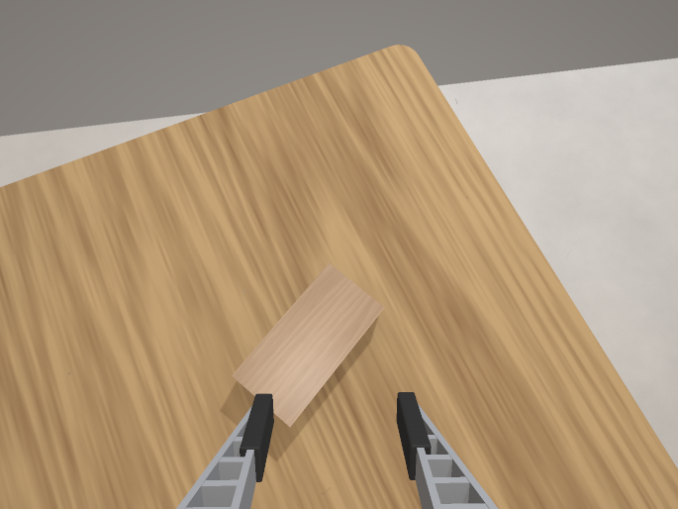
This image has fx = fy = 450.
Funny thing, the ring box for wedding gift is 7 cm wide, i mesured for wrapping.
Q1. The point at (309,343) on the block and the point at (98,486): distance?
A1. 15 cm

